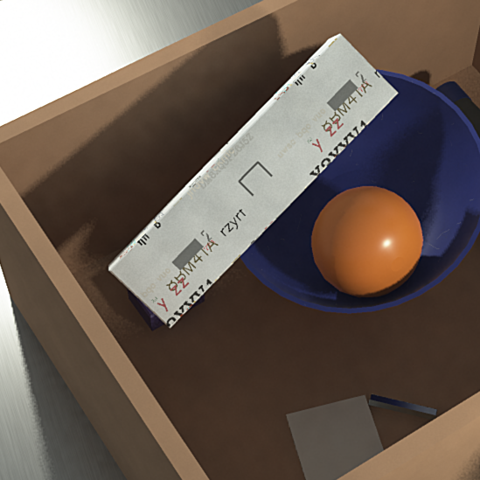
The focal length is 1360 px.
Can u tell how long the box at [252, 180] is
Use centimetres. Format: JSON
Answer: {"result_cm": 19}
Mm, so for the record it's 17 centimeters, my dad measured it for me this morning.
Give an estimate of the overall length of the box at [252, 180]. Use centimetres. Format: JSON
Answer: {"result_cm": 17}
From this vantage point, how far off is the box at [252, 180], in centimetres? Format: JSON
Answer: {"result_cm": 70}
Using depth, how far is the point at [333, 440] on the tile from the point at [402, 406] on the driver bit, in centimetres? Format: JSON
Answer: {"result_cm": 4.5}
